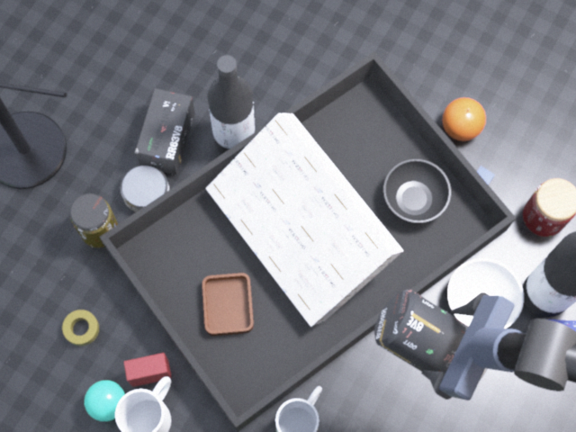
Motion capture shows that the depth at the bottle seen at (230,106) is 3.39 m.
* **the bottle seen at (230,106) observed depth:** 3.39 m
